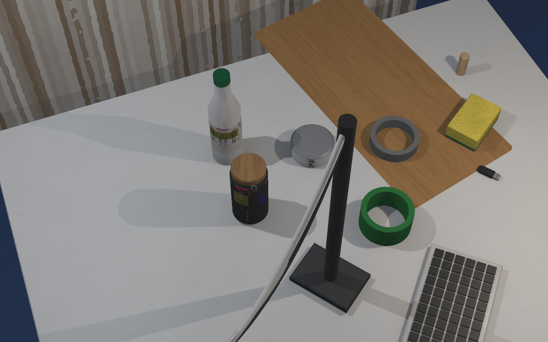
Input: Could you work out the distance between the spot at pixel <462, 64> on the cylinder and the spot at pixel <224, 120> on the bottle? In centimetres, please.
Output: 54 centimeters
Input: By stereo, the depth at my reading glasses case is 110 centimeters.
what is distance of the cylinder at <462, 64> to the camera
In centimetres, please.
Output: 172 centimeters
